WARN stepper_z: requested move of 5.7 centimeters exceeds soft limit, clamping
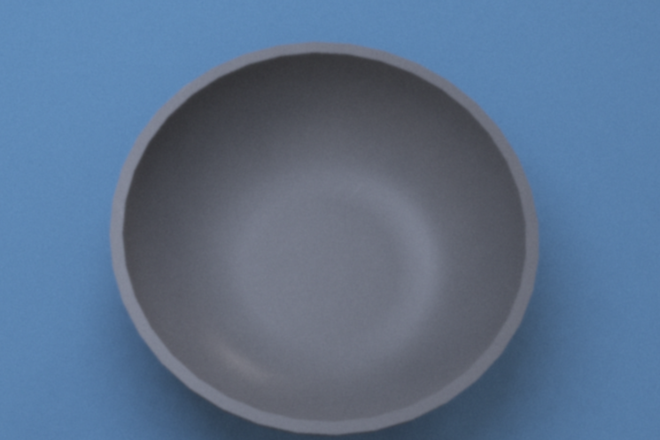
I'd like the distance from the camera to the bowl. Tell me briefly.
Approximately 44.6 centimeters.
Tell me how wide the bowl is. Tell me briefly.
That'd be about 10.1 centimeters.
